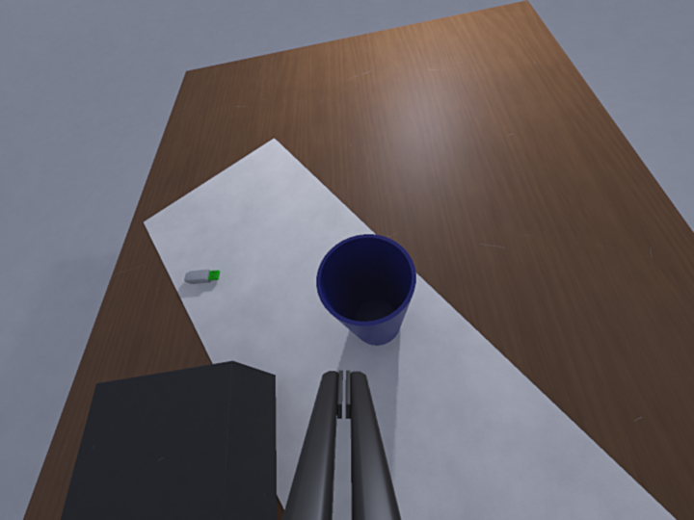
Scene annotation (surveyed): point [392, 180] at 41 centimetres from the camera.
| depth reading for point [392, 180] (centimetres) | 41 |
